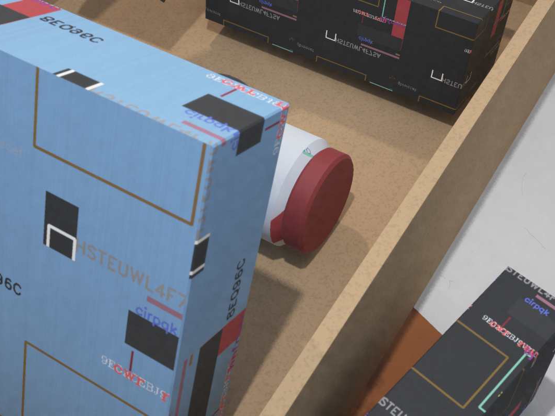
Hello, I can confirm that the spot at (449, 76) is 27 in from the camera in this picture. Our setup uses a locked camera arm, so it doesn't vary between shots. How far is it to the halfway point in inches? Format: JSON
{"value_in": 13.5}
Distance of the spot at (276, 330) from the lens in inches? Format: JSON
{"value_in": 23.8}
